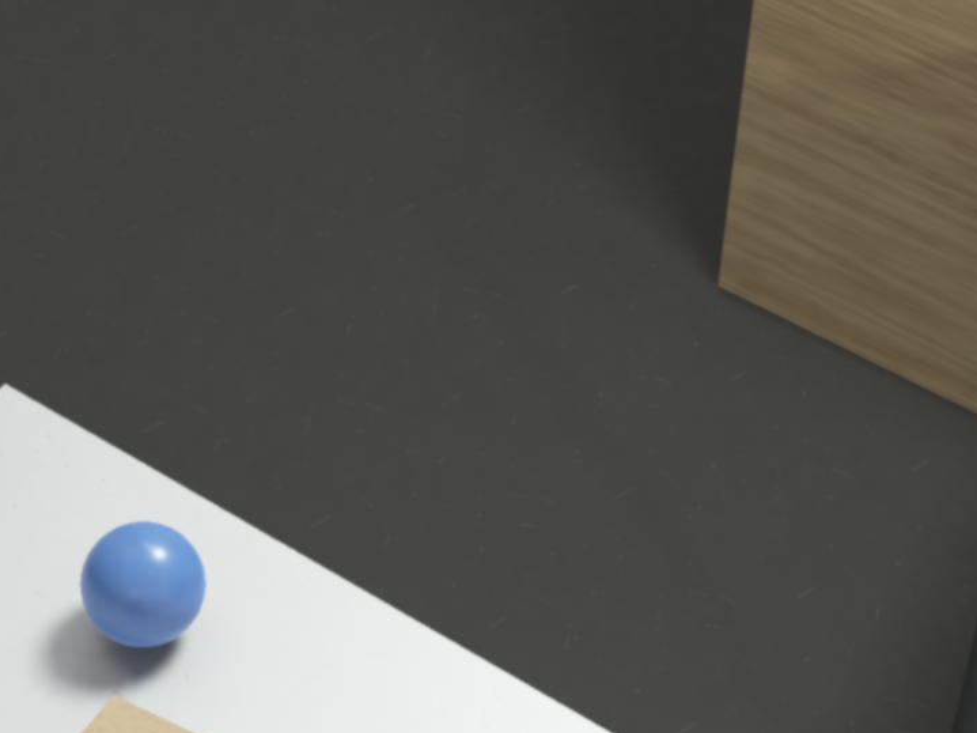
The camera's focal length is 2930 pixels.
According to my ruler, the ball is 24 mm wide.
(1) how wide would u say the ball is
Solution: 24 mm.
